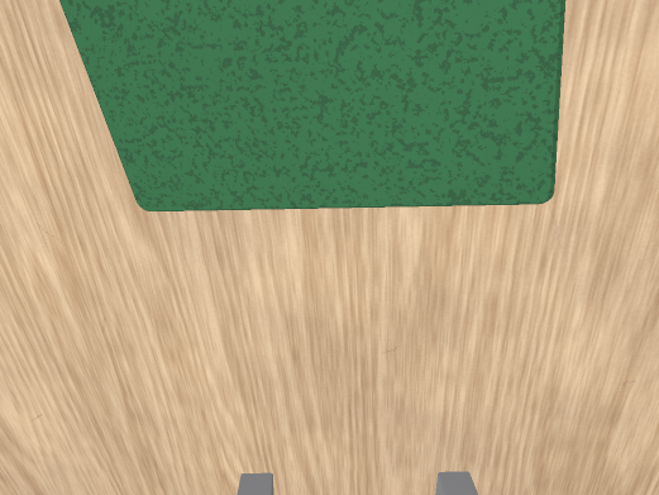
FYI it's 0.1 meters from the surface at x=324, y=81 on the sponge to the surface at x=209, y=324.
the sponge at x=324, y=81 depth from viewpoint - 0.11 meters
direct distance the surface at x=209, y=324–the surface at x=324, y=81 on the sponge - 0.1 meters
